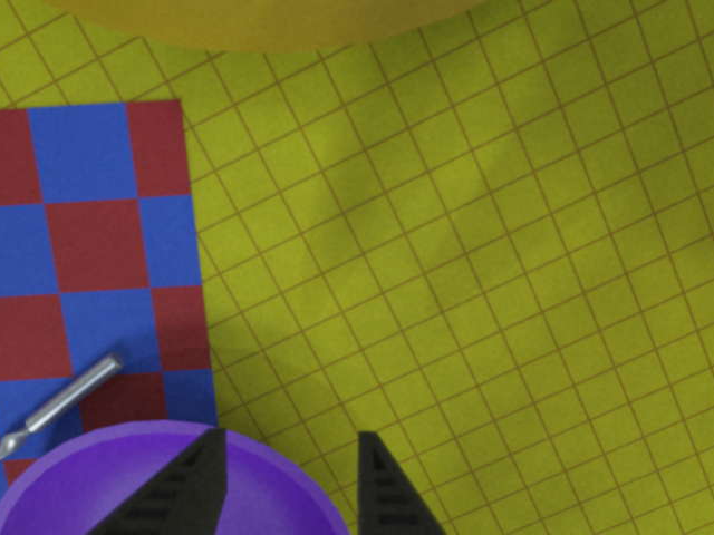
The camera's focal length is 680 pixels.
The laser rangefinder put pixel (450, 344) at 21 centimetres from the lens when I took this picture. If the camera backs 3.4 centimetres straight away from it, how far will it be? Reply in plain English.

It works out to 24.4 centimetres.

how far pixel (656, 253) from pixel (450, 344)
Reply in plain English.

In the real scene, pixel (656, 253) and pixel (450, 344) are separated by 6.7 centimetres, point to point.

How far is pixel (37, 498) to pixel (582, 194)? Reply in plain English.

As the crow flies, pixel (37, 498) to pixel (582, 194) is 18.4 centimetres.

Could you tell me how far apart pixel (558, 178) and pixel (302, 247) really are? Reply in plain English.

Measured point to point, pixel (558, 178) and pixel (302, 247) are 7.7 centimetres apart.

